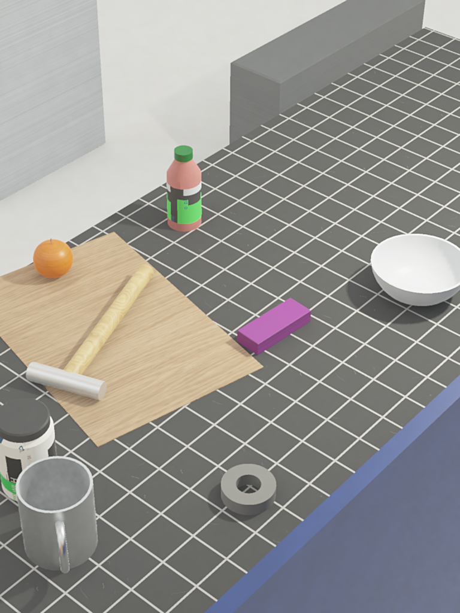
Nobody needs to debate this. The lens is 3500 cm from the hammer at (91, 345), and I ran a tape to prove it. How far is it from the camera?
That 3500 cm doesn't fit this picture. I'd estimate 171 cm.

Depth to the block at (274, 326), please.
176 cm

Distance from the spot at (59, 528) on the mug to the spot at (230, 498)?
23 cm

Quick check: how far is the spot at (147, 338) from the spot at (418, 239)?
45 cm

